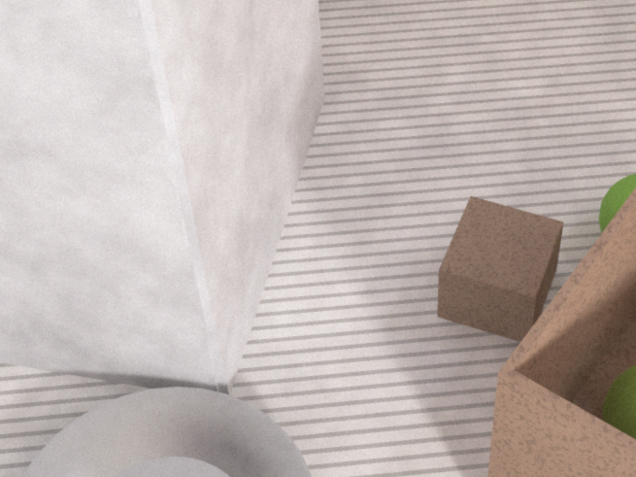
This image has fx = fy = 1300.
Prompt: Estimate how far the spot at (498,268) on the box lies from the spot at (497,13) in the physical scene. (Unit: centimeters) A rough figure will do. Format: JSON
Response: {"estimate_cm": 32}

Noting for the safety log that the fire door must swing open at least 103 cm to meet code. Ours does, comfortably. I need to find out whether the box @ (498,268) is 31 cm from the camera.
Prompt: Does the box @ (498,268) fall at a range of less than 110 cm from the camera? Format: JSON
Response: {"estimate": true}

